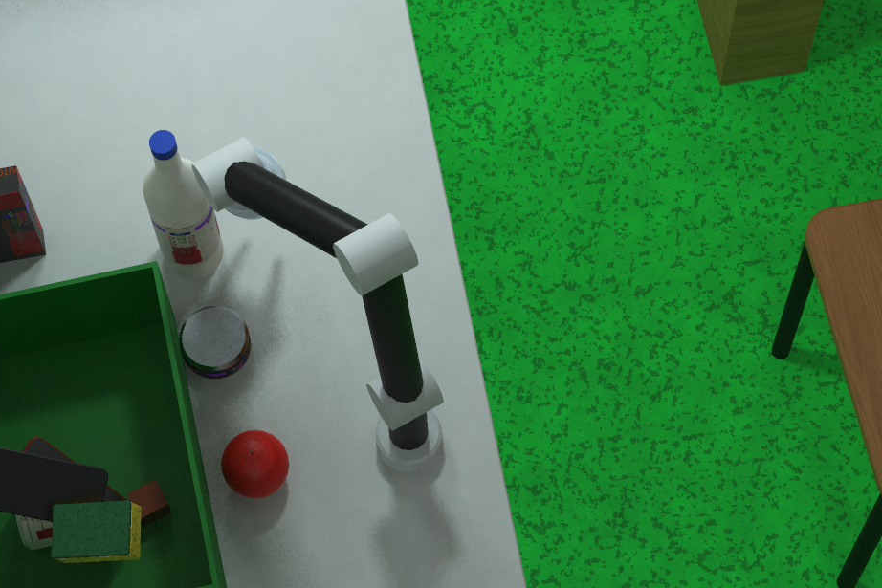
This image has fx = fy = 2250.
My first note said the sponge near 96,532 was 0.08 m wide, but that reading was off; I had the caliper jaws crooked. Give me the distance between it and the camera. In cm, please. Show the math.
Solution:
Actual size ≈ 6.4 cm
Endpoints: (95, 502), (97, 560)
Apparent size = sqrt((97 - 95)^2 + (560 - 502)^2) = 58 px
Depth = focal length * actual size / apparent size = 2250 * 6.4 / 58 = 248.3 cm
